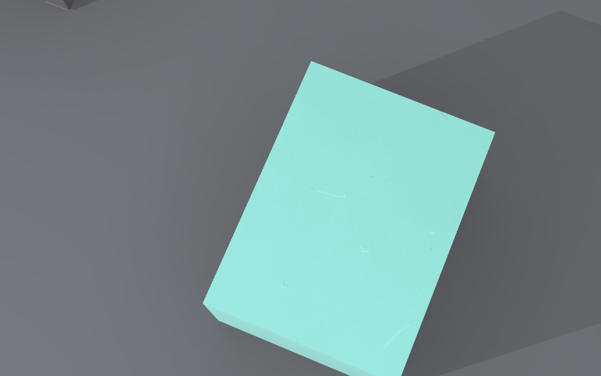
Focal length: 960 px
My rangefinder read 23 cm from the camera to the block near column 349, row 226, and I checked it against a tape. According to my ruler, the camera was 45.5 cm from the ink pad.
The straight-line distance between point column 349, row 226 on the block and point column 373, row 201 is 0.8 cm.
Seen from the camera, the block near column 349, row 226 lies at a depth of 23 cm.
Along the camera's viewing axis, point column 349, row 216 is 23.1 cm out.
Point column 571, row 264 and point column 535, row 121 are 4.2 cm apart.
